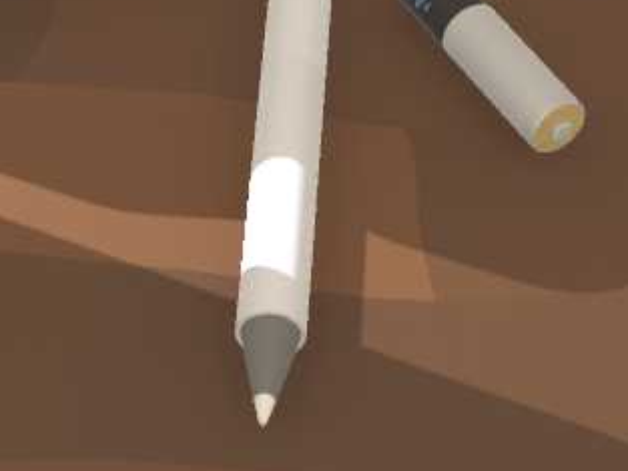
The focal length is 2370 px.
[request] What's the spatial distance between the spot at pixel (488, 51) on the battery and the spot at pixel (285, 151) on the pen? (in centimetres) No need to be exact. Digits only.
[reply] 4
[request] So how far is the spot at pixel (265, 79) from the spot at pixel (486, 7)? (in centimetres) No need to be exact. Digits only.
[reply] 4
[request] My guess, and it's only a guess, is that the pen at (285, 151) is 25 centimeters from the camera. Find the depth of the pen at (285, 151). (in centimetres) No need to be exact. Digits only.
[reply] 37
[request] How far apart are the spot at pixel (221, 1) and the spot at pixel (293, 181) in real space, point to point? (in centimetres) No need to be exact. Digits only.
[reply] 6
